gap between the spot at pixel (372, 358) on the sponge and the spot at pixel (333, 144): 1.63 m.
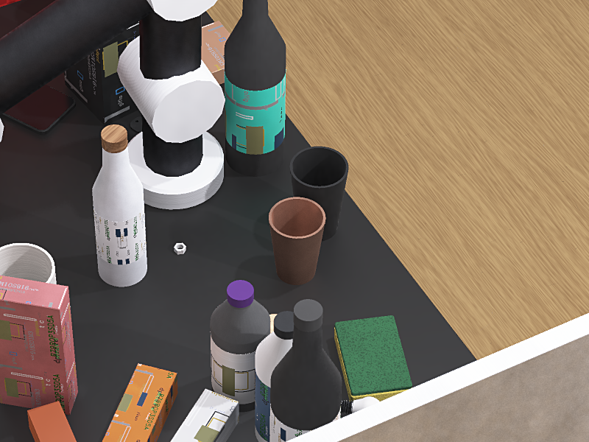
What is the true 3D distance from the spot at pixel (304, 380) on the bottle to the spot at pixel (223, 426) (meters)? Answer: About 0.22 m.
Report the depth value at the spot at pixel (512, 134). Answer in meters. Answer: About 4.17 m.
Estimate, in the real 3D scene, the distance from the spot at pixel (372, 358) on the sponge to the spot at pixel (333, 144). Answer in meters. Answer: 1.63 m.
